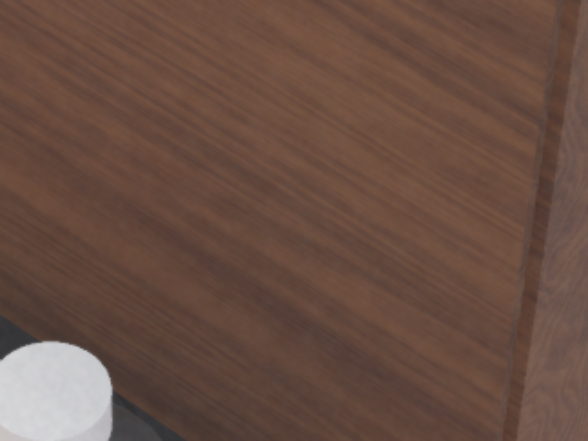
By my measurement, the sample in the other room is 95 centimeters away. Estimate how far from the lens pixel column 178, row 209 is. 77.8 centimeters.
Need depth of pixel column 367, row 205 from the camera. 71.9 centimeters.
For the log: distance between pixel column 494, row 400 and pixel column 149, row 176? 11.5 centimeters.
